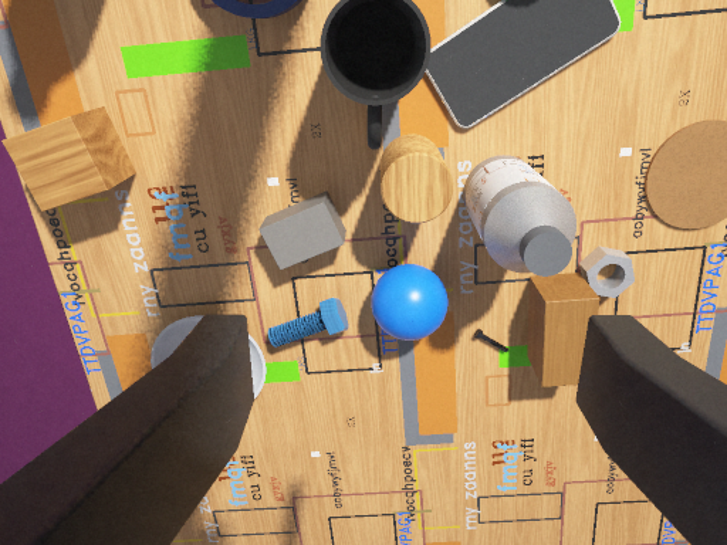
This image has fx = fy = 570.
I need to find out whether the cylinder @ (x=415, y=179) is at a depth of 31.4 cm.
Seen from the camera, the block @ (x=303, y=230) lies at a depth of 46.8 cm.
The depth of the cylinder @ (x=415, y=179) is 40.6 cm.
